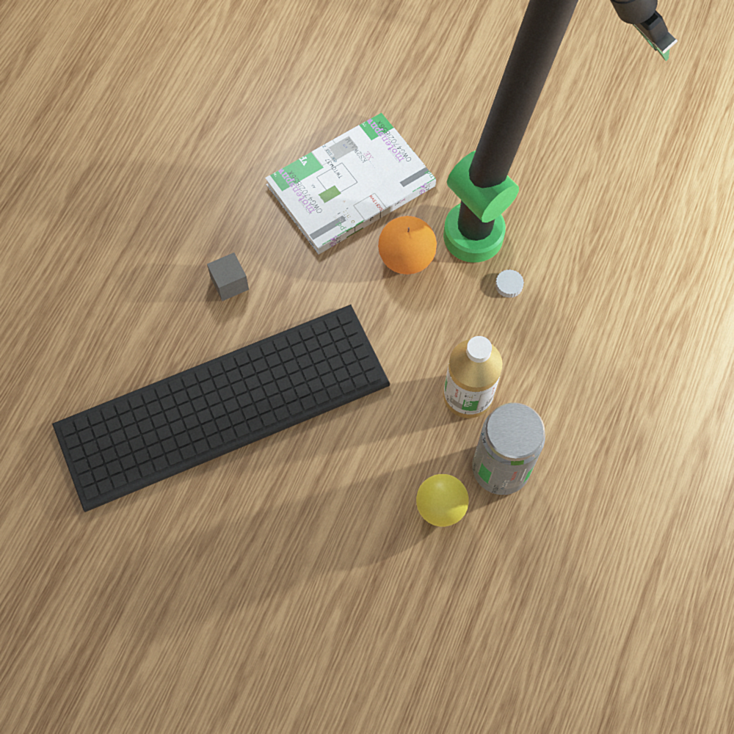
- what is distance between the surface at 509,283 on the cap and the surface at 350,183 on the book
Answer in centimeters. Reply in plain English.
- ~28 cm
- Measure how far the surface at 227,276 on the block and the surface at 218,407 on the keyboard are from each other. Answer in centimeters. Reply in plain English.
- About 18 cm, straight-line.
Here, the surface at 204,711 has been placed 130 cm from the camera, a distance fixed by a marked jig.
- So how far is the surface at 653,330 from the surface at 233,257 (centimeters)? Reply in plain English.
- I get 56 cm.
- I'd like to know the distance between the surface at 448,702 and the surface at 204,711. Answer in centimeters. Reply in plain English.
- Straight line: 28 cm.
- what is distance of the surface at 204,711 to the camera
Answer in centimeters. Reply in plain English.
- It's 130 cm.
